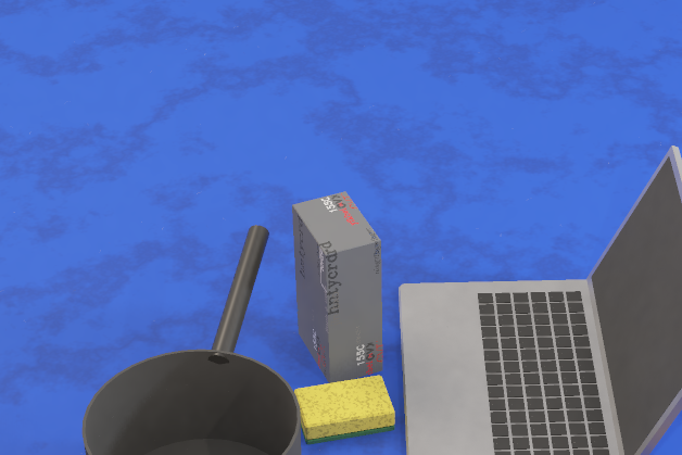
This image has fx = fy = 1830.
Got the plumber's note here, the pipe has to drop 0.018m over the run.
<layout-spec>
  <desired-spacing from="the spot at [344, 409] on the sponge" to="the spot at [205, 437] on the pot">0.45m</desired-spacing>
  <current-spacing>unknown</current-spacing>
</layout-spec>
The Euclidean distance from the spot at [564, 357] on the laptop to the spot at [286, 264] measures 0.35m.
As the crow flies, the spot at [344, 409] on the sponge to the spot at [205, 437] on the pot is 0.14m.
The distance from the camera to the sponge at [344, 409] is 1.81m.
